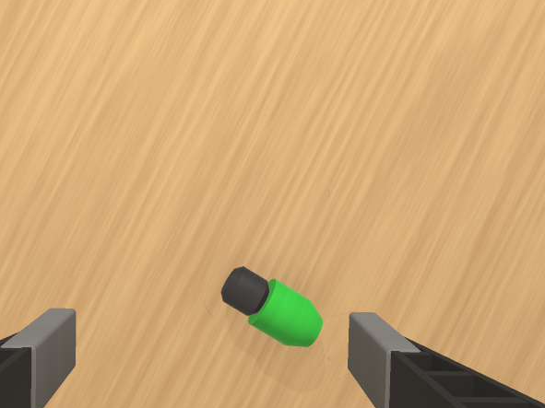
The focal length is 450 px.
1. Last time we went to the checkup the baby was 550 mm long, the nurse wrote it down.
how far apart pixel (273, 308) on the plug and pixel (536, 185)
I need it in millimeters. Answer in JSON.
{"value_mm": 114}
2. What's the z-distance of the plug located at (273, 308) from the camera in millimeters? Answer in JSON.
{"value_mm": 151}
